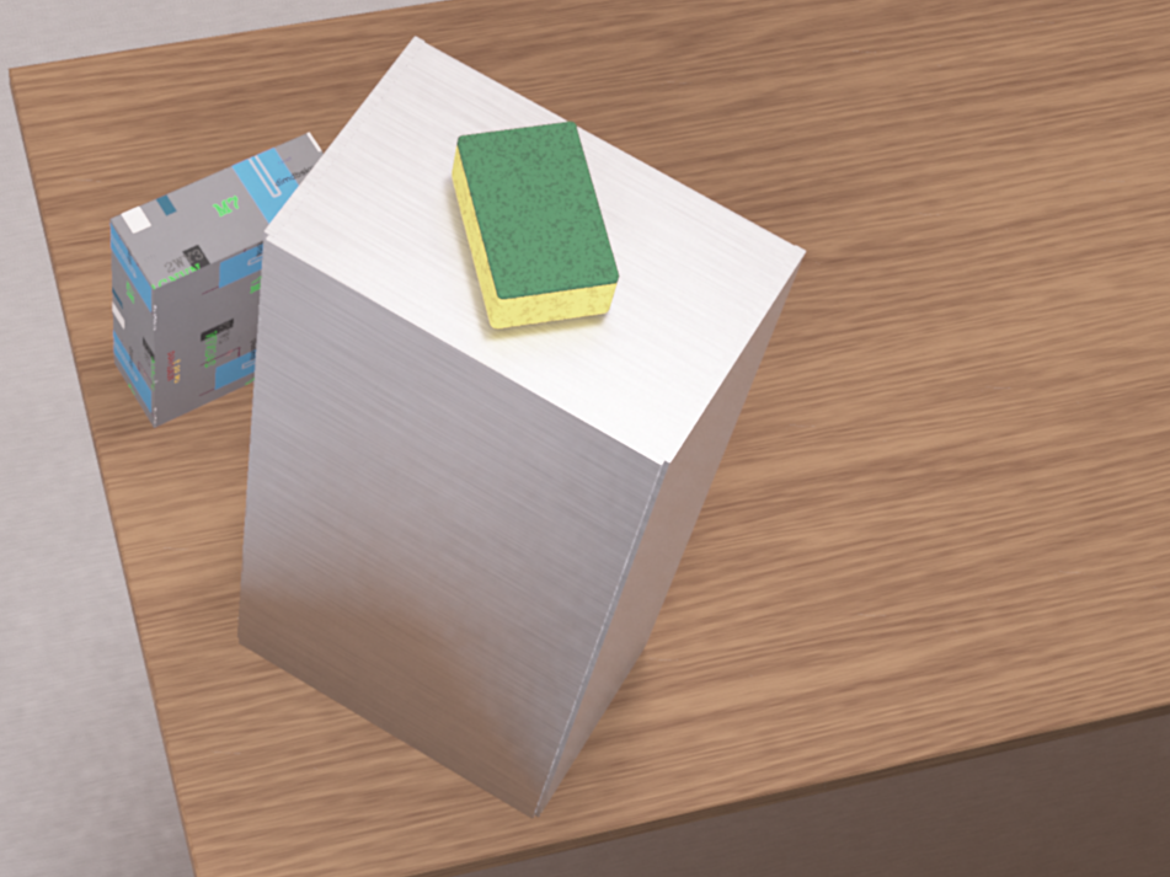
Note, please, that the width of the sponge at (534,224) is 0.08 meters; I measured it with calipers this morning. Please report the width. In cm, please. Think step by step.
Actual span = 8.0 cm, as given
So the width is 8.0 cm.
